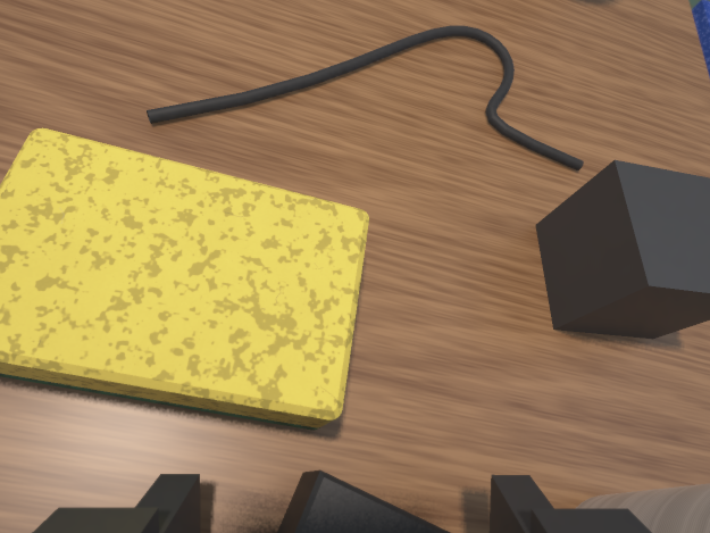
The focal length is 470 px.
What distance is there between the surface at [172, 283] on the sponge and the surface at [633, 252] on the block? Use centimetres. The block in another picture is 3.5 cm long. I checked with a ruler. approximately 13.9 cm
